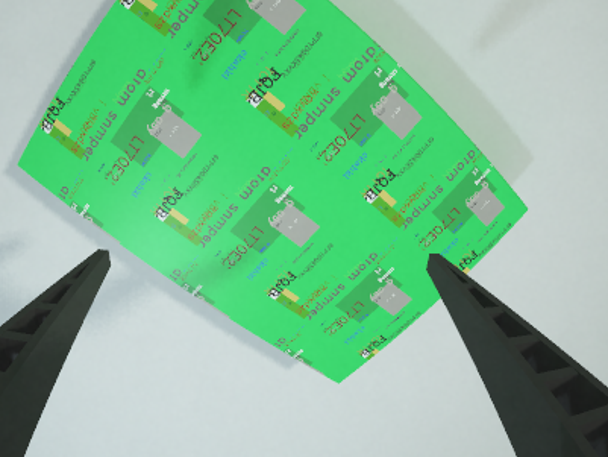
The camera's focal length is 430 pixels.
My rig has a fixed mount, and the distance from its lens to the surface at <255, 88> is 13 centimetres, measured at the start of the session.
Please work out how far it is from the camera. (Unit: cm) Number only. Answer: 13
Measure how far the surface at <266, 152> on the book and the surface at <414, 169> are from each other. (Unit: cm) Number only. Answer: 5
